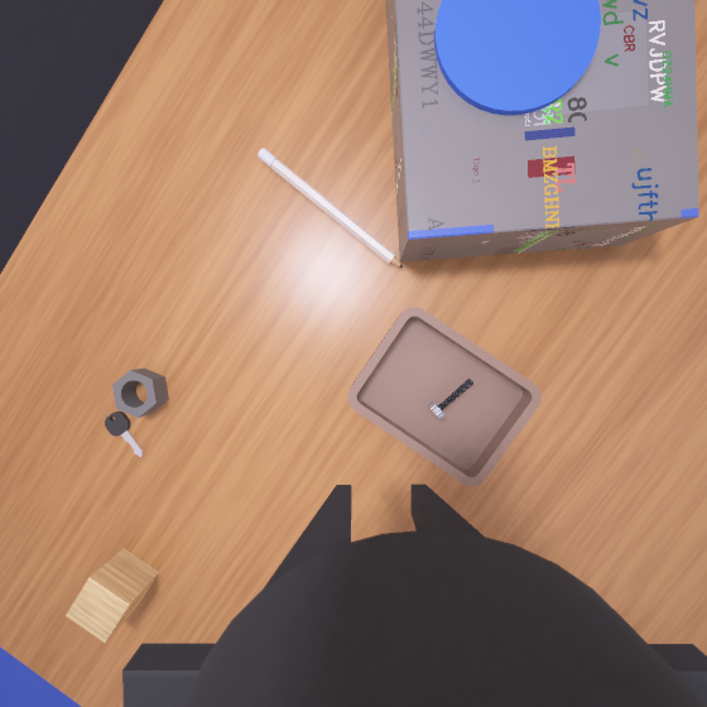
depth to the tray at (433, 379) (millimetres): 263
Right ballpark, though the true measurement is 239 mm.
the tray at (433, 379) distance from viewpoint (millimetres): 239
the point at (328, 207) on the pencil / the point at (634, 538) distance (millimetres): 310
